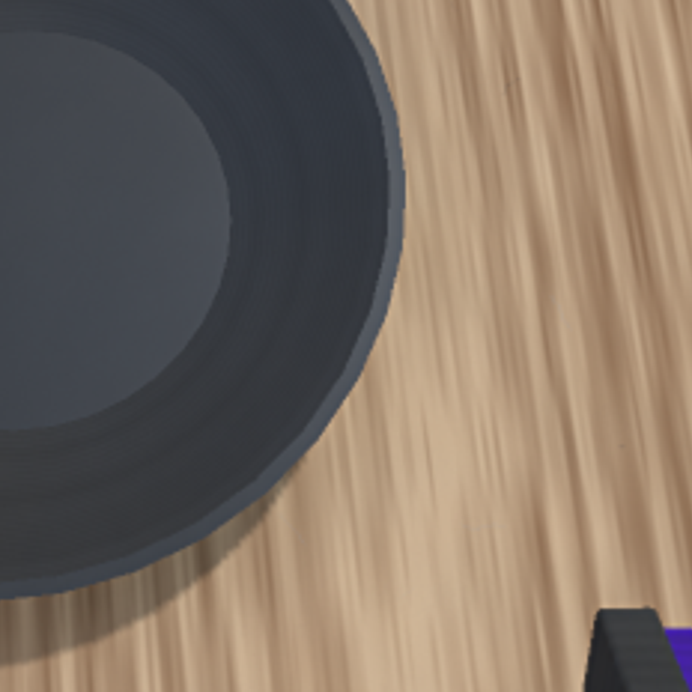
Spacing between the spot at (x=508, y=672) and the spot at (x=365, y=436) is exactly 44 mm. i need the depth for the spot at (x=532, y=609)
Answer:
The camera is 188 mm from the spot at (x=532, y=609).
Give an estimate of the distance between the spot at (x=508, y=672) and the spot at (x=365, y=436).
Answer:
You said it's 44 mm.
